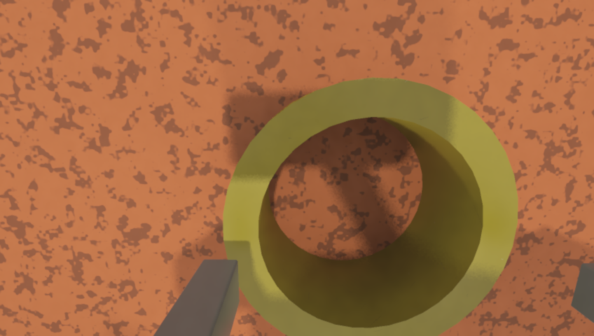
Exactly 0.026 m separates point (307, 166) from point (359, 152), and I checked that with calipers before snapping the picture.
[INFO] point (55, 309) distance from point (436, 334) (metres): 0.185
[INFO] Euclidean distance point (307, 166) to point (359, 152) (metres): 0.026
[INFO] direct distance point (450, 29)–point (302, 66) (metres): 0.067
